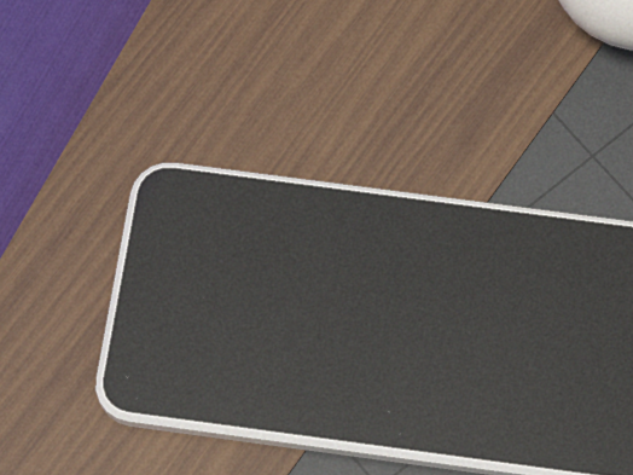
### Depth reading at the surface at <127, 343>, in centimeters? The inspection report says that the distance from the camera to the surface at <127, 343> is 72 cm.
72 cm

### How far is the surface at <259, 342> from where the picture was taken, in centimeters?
Approximately 72 cm

